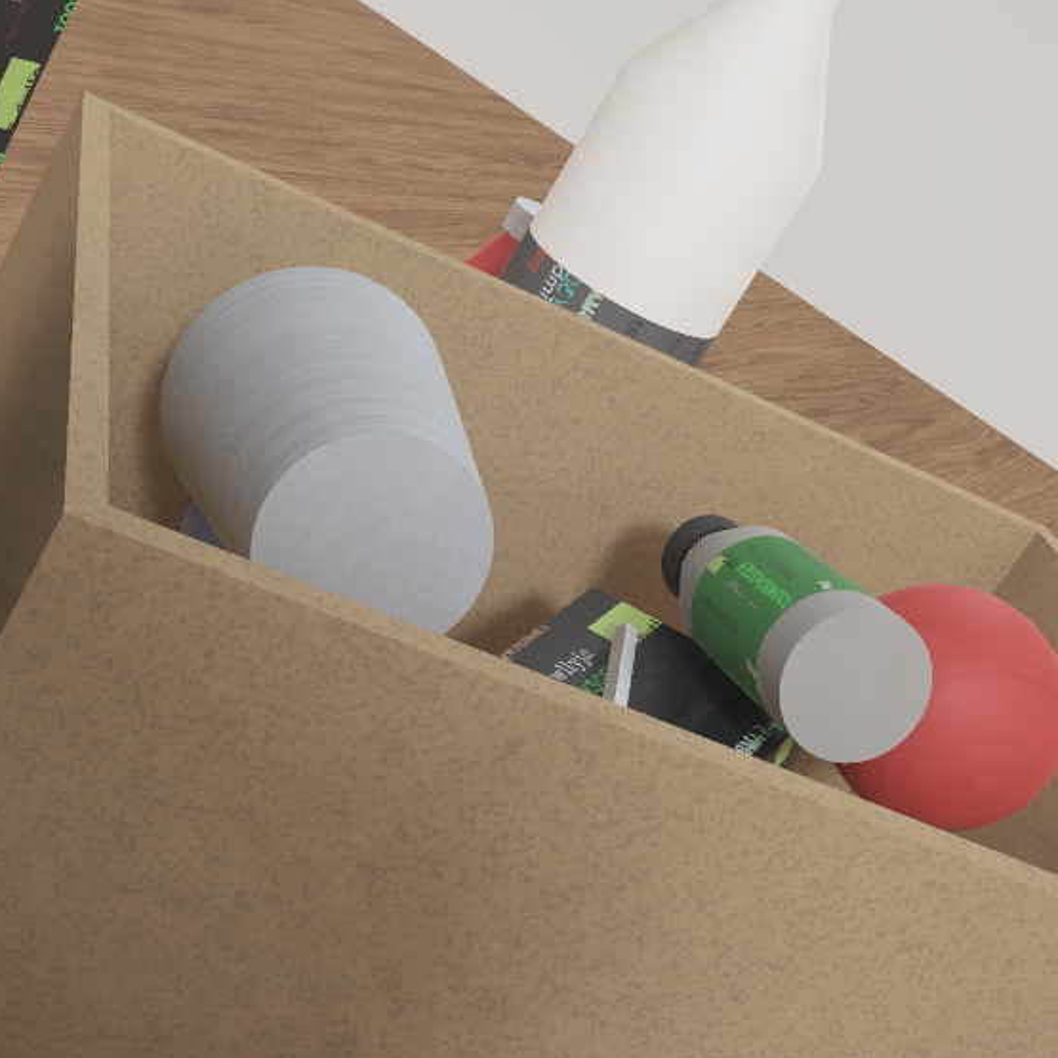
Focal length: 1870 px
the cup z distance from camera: 17.4 in.
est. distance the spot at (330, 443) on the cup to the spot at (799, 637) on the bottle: 5.4 in.
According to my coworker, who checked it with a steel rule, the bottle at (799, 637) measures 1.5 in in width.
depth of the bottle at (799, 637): 17.8 in.
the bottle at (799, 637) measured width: 1.5 in.
